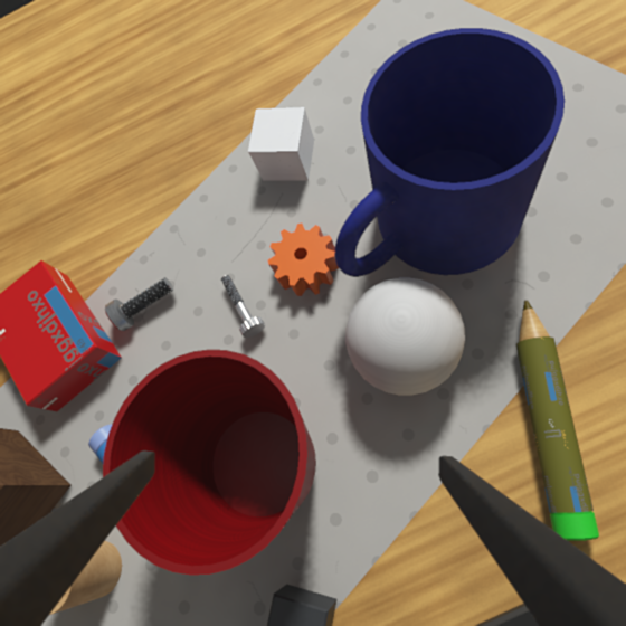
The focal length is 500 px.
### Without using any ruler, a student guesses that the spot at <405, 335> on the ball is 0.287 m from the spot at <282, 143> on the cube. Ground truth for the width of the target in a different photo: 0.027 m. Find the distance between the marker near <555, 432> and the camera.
0.228 m

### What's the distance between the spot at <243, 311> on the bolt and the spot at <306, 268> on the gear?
0.044 m

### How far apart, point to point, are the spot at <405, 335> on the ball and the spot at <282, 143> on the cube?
0.146 m

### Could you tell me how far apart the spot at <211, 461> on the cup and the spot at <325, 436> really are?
0.062 m

